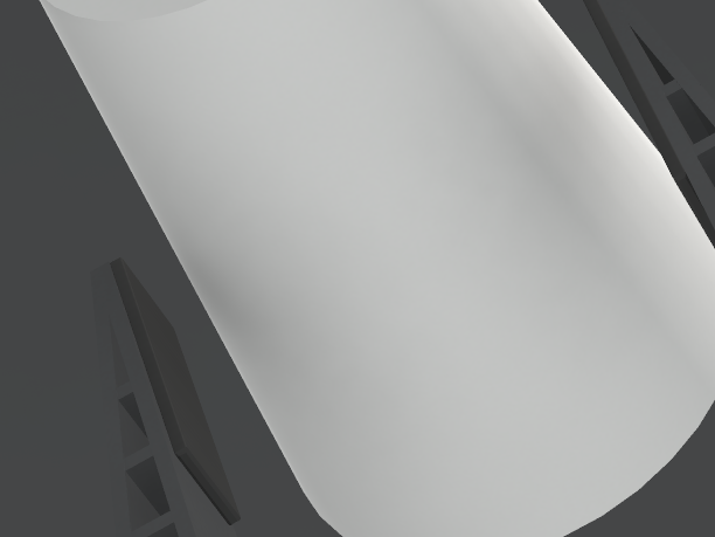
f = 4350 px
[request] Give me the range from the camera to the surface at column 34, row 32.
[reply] 2317 millimetres
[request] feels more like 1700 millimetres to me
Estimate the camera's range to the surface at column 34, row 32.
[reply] 2317 millimetres
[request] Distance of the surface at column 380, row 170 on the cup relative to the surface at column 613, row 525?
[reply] 1420 millimetres
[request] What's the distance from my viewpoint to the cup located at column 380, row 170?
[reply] 602 millimetres
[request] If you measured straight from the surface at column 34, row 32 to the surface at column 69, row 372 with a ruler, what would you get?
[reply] 283 millimetres
